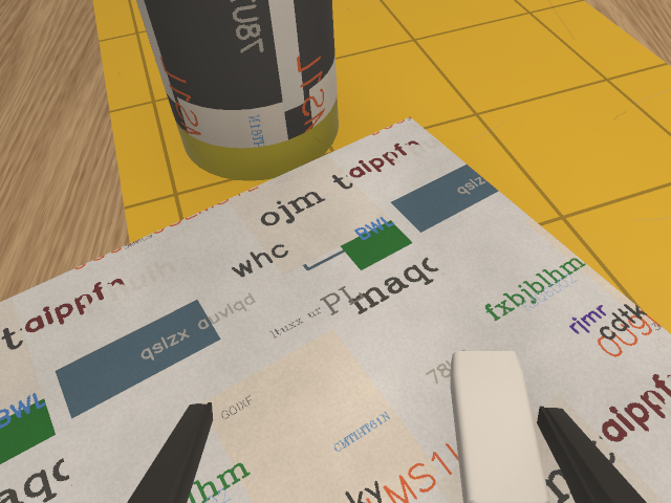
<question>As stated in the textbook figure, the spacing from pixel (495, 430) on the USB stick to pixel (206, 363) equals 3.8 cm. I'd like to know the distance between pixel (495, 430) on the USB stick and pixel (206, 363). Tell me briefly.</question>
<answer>Measured in 3D, the distance from pixel (495, 430) on the USB stick to pixel (206, 363) is 3.8 cm.</answer>
